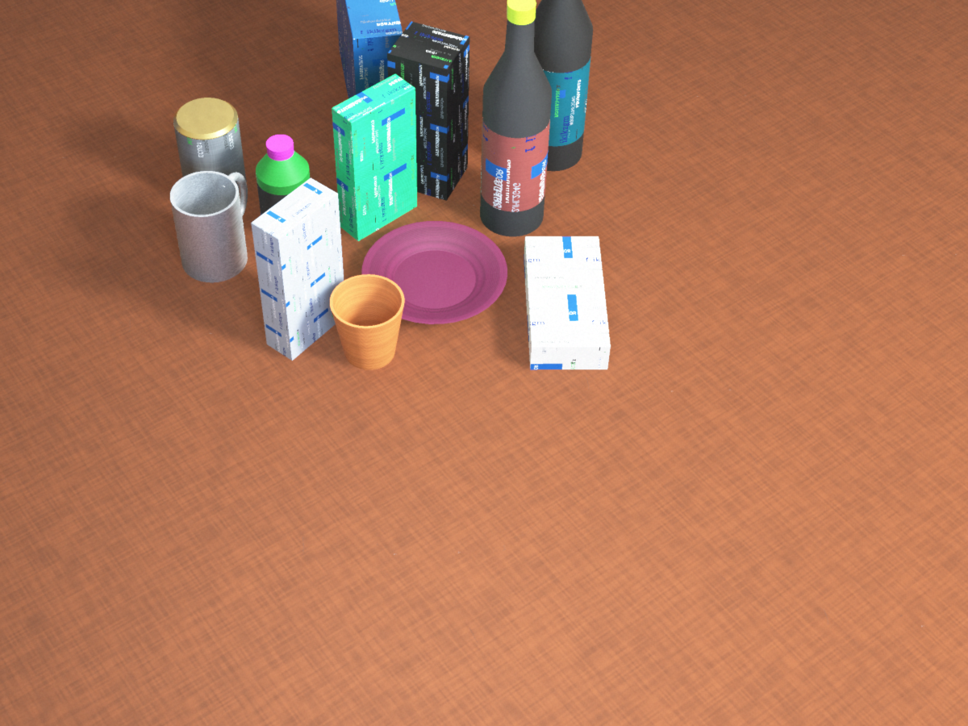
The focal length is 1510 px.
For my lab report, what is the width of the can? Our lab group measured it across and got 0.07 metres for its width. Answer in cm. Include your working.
Actual span = 7.0 cm (as stated)
There's nothing to calculate: the width is 7.0 cm.
